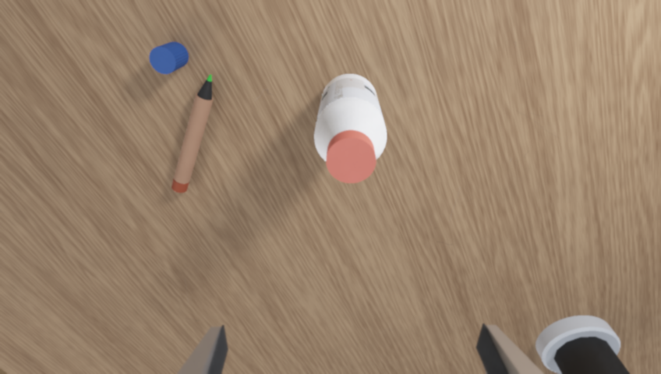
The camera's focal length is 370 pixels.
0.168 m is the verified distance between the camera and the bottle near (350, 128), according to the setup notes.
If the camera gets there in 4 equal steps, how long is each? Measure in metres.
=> 0.042 m
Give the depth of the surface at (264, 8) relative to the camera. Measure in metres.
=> 0.216 m
